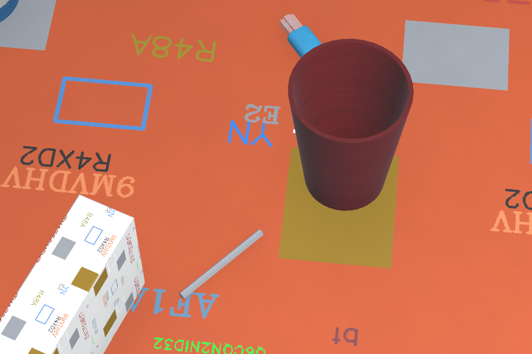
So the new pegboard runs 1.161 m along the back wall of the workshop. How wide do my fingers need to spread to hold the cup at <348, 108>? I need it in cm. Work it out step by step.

Distance ≈ 94.7 cm
Endpoints: (289, 103), (398, 141)
Apparent size = √((398 - 289)² + (141 - 103)²) = 115 px
Focal length ≈ 1490 px
Actual size = distance × apparent size / focal length = 94.7 × 115 / 1490 = 7.3 cm
